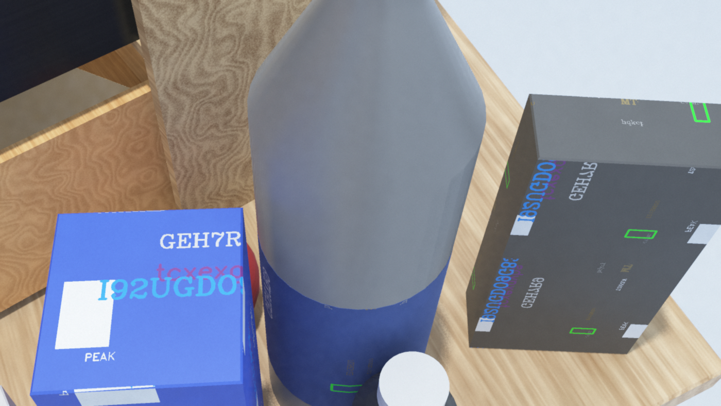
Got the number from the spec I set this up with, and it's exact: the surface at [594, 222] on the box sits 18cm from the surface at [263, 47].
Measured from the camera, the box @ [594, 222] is 35.5cm away.
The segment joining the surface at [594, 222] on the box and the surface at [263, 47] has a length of 18cm.
